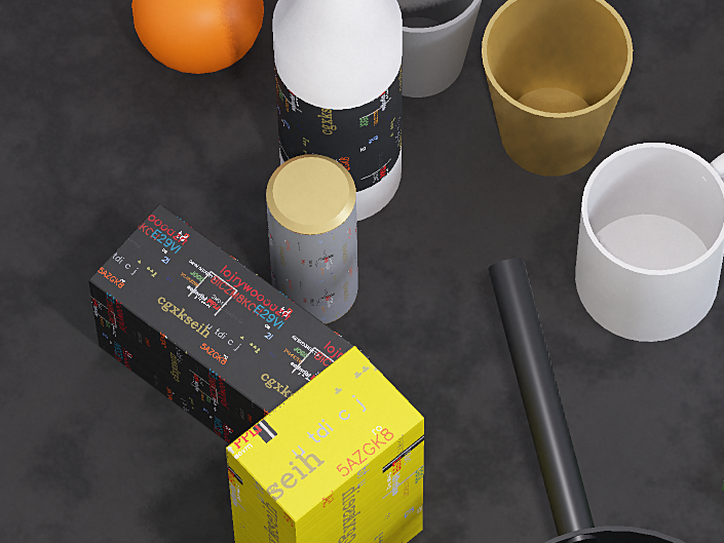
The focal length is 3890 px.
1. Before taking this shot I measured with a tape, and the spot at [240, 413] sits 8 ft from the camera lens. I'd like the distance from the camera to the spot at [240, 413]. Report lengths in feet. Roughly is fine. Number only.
8
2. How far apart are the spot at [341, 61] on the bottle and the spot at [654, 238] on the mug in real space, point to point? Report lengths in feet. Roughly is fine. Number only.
1
